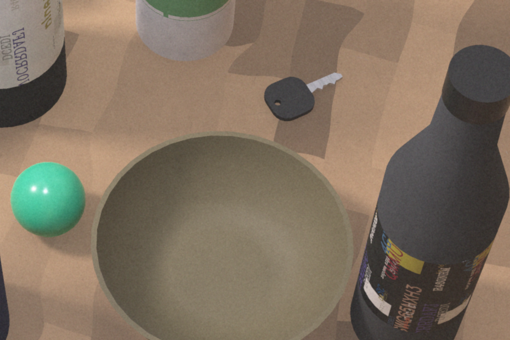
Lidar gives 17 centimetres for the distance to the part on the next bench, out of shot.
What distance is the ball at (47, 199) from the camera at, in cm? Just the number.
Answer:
87
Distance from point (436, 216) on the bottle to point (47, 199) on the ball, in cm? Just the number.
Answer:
23
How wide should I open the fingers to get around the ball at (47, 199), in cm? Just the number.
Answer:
4.1
